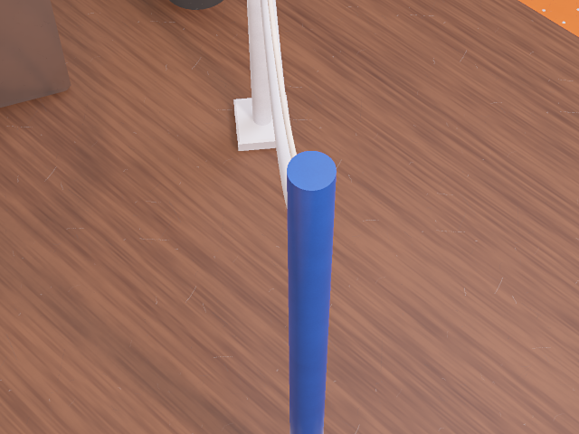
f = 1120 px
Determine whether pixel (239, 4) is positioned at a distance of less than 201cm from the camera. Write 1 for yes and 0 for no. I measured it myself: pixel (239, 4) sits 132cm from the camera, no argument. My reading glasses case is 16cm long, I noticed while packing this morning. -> 1
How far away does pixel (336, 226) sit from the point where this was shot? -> approximately 114cm
